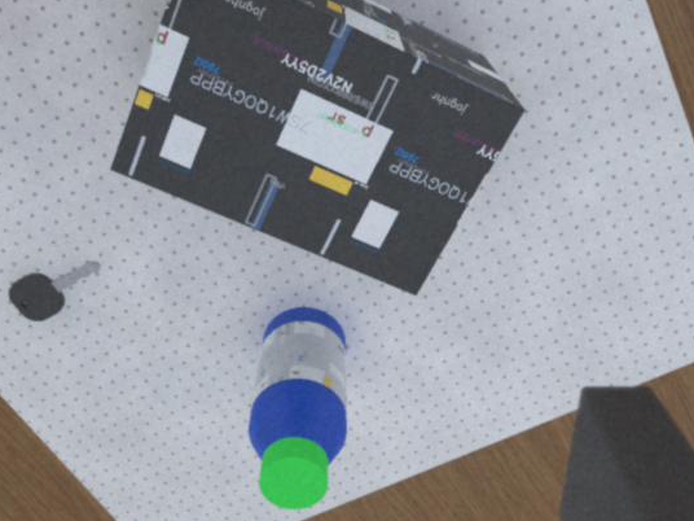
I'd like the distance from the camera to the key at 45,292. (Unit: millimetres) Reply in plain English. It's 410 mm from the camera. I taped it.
The z-distance from the camera to the key at 45,292 is 410 mm.
